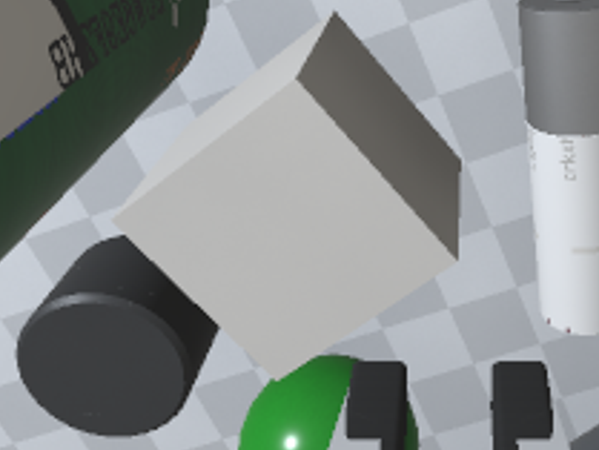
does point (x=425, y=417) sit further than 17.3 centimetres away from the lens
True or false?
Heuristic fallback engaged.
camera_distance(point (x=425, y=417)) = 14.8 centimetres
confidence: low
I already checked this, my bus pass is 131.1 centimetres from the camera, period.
true
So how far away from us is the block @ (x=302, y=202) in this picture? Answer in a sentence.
The camera sees the block @ (x=302, y=202) at a depth of 15 centimetres.
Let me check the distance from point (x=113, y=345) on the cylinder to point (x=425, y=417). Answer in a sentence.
Going straight from point (x=113, y=345) on the cylinder to point (x=425, y=417) covers 7.8 centimetres.
